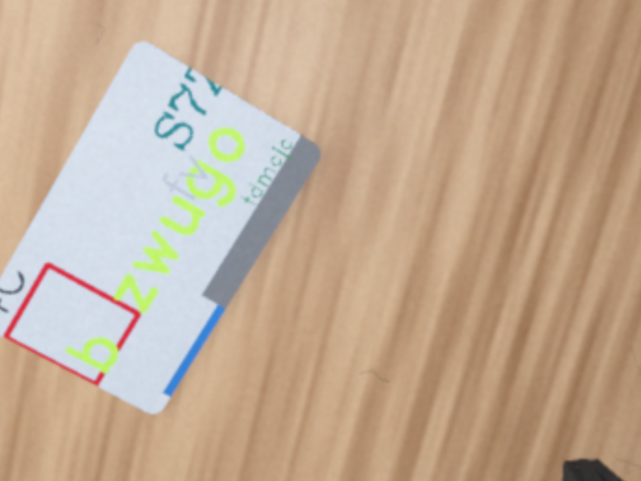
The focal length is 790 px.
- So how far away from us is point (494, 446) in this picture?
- 22.8 centimetres
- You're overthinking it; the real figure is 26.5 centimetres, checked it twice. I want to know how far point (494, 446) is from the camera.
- 26.5 centimetres
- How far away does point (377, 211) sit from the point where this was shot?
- 24 centimetres
